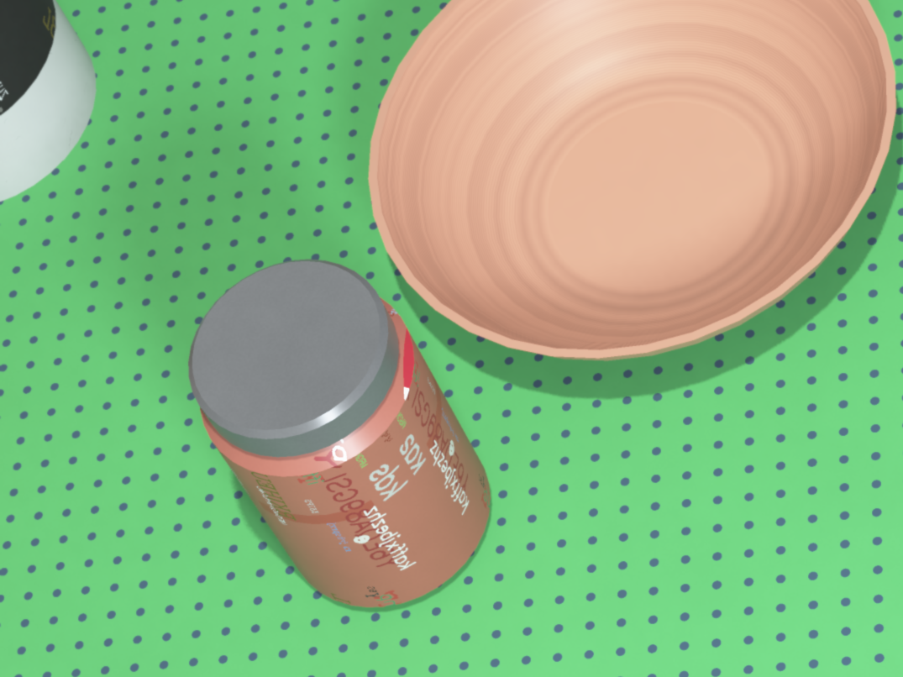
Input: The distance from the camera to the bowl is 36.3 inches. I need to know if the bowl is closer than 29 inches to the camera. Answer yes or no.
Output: no
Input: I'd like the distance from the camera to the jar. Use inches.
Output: 31.8
